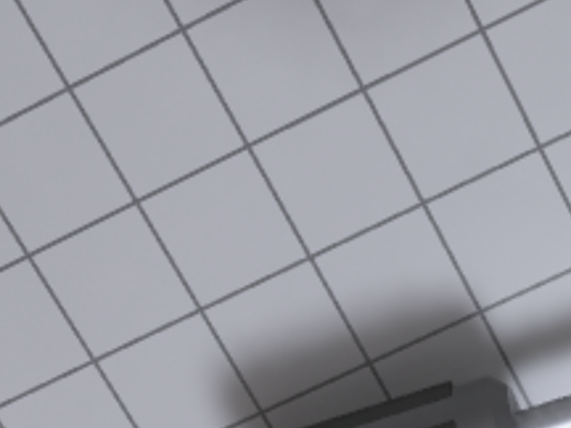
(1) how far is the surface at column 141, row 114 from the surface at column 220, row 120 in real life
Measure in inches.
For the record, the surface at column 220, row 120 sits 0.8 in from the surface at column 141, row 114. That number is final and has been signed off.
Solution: It comes to 0.8 in.
